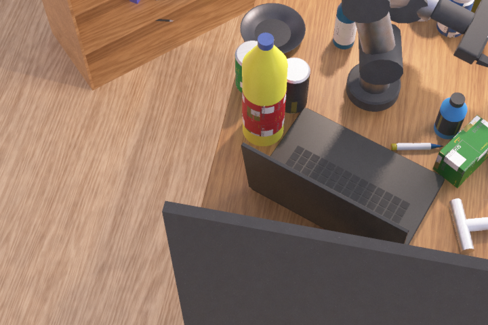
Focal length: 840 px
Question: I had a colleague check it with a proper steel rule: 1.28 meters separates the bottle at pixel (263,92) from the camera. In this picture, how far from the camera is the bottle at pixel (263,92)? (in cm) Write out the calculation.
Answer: Depth = 128.0 cm (given)
Answer: 128.0 cm
